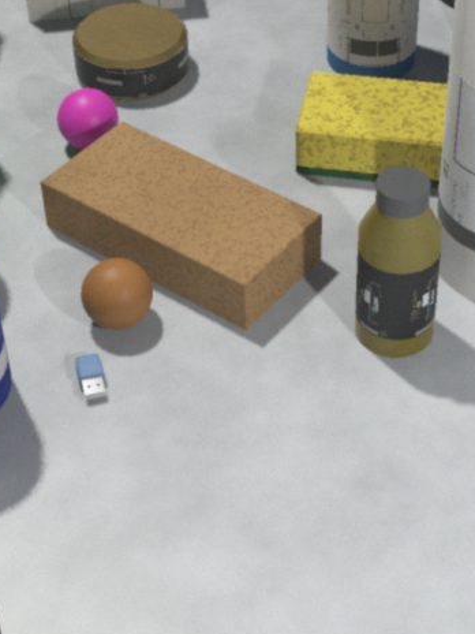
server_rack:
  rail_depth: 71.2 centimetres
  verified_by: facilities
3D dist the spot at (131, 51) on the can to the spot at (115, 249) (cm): 18.9
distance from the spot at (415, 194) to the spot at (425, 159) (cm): 17.1
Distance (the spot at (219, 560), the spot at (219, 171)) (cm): 27.3
